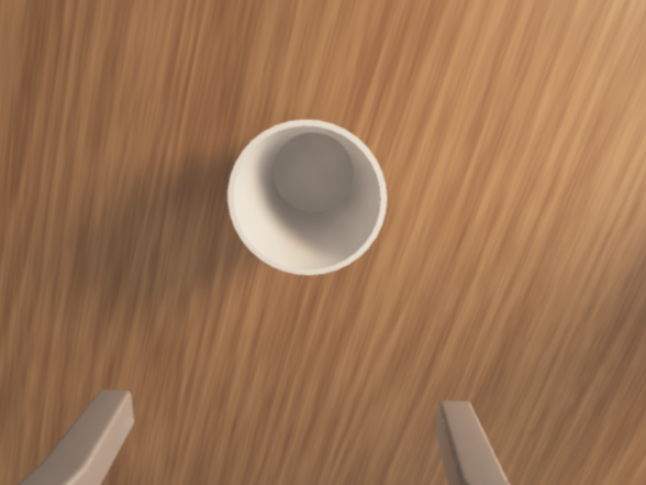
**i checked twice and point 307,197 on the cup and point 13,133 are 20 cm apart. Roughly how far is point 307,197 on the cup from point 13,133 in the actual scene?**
20 cm.

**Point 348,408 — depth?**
~44.5 cm.

